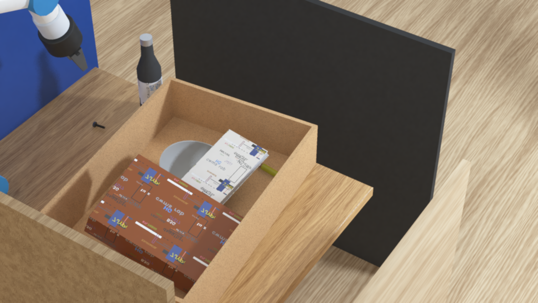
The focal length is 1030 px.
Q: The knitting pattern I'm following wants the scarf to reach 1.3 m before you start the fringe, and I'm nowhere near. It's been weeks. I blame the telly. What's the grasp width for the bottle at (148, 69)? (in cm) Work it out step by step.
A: Depth ~ 250.4 cm
Endpoints: (136, 70), (160, 68)
Size in pixels = sqrt((160 - 136)**2 + (70 - 68)**2) = 24 px
True size = depth * size in pixels / focal length = 250.4 * 24 / 1030 = 5.8 cm
